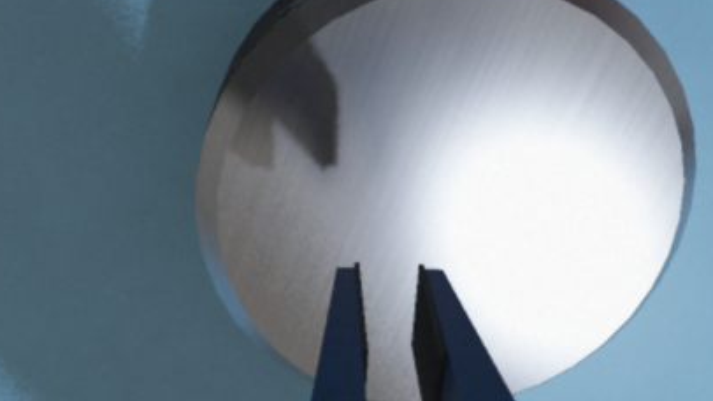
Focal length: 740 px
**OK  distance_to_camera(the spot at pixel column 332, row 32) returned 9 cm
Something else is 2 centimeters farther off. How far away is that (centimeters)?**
11 centimeters.

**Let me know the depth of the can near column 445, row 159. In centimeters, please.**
9.8 centimeters.

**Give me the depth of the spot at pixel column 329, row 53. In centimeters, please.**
9.1 centimeters.

